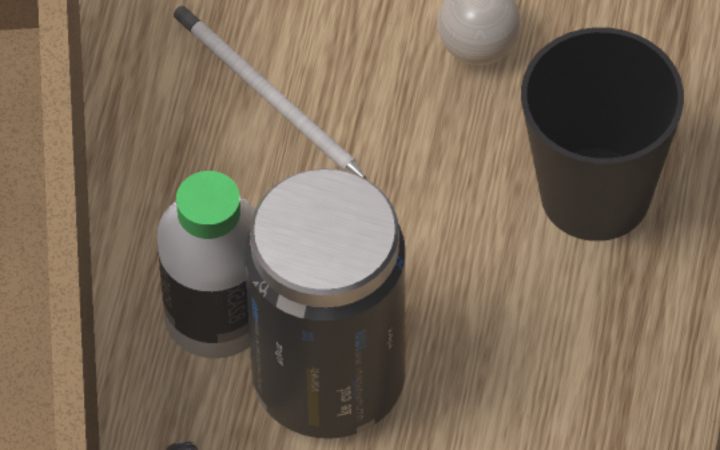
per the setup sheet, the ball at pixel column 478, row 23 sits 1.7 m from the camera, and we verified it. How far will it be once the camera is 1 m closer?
0.7 m

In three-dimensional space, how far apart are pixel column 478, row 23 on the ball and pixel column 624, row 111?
approximately 0.07 m

